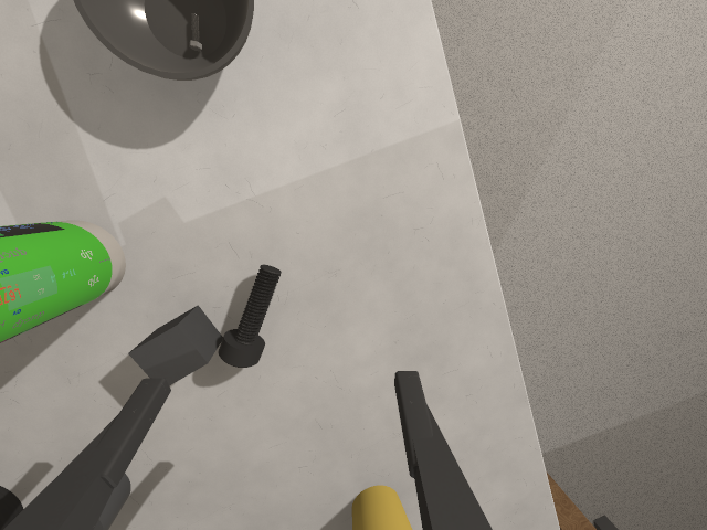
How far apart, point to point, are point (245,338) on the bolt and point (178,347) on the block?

Around 4.2 centimetres.

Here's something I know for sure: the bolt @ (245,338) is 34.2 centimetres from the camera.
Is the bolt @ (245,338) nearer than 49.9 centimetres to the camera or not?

Yep.

